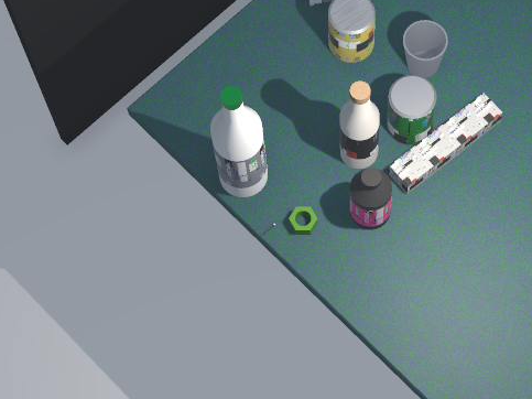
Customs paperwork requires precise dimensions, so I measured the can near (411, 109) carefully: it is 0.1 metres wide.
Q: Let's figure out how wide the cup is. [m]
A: 0.09
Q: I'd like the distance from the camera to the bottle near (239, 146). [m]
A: 3.28
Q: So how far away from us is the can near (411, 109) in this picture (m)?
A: 3.45
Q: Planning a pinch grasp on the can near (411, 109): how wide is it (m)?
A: 0.1
